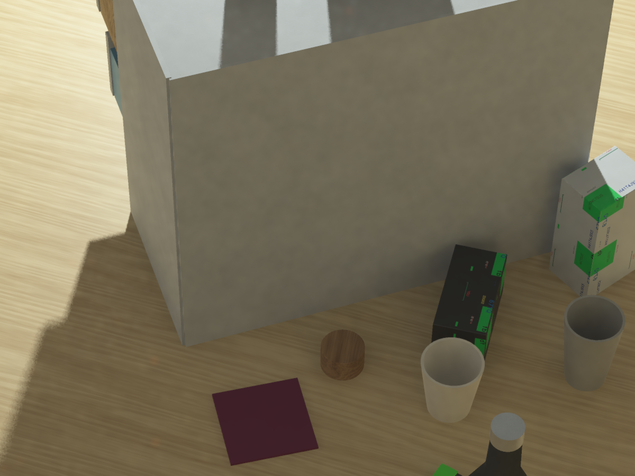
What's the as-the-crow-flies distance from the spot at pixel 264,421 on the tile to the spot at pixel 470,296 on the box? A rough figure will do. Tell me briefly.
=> Estimated: 1 foot.
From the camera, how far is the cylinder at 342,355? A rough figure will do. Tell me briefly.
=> 8 feet.
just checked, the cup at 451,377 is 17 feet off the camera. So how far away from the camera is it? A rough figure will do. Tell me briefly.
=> Depth: 17 feet.
